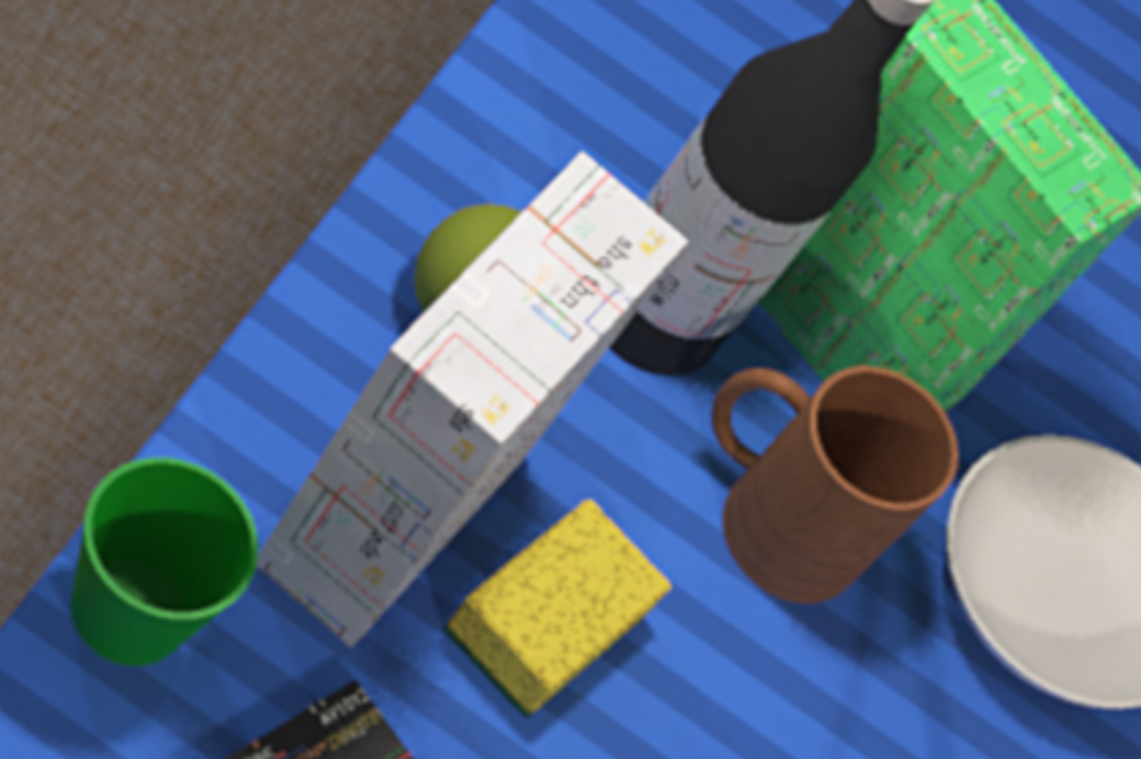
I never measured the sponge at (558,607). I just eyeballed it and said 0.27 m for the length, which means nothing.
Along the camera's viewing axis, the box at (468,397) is 1.42 m out.
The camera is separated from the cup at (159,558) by 1.57 m.
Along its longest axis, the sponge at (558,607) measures 0.1 m.
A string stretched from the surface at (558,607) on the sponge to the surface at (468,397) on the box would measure 0.2 m.
